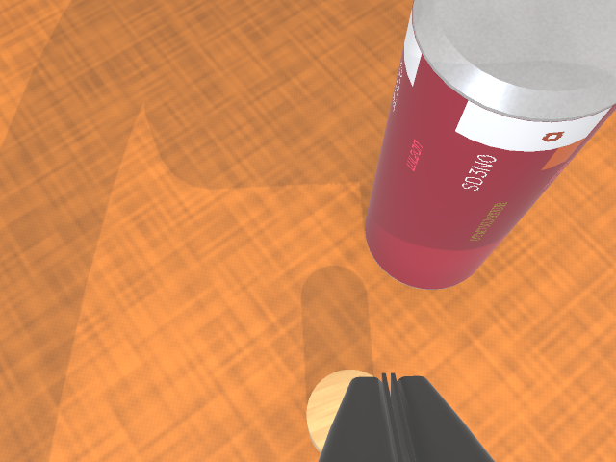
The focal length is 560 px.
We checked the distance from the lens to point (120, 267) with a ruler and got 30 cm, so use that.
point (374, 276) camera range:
29.7 cm
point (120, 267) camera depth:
30 cm
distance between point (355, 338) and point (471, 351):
5.8 cm
